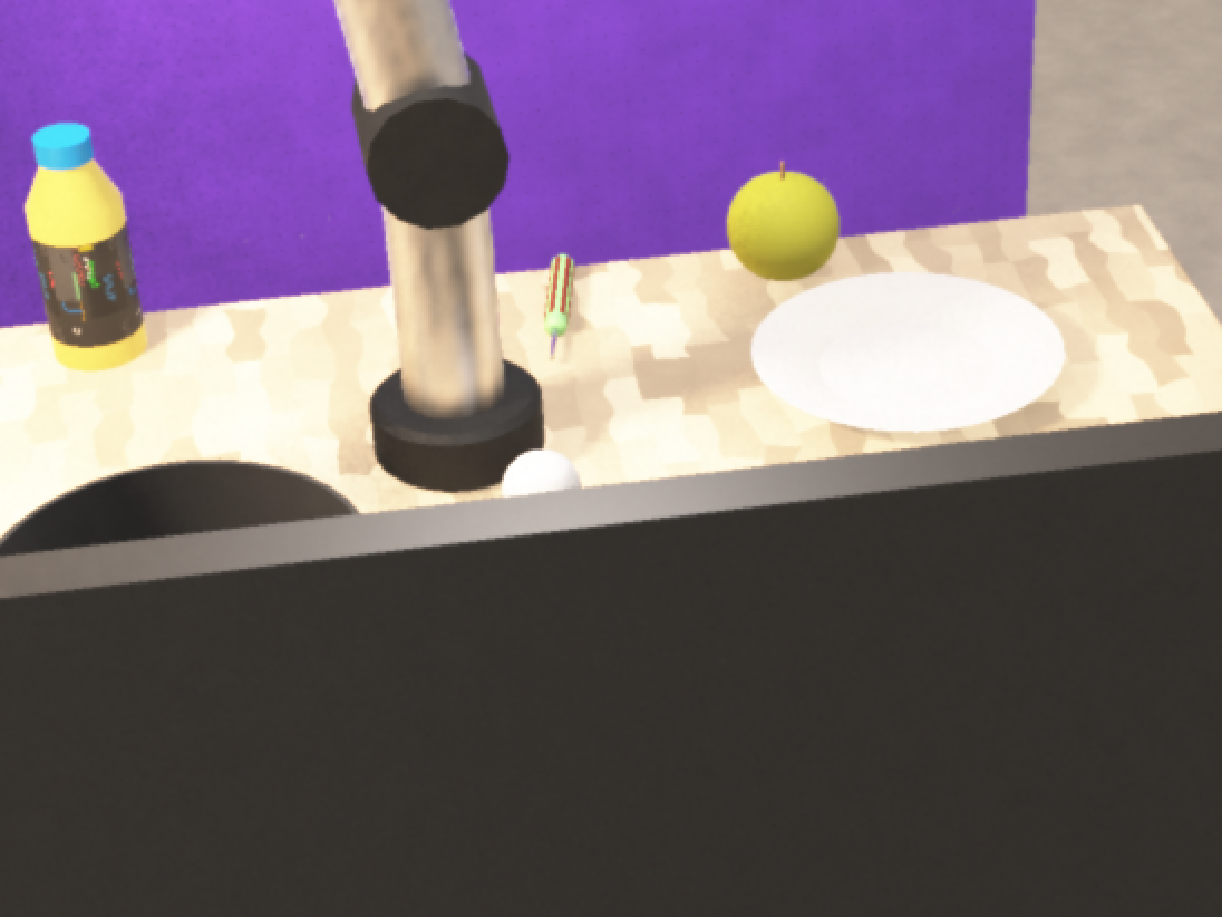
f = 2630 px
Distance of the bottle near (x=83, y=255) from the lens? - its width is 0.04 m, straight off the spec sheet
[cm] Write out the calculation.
Actual span: about 4.0 cm (as stated)
Edge pixels: (34, 256), (128, 237)
Span in pixels = sqrt((128 - 34)^2 + (256 - 237)^2) = 96 px
Distance = focal length * actual span / span in pixels = 2630 * 4.0 / 96 = 109.6 cm
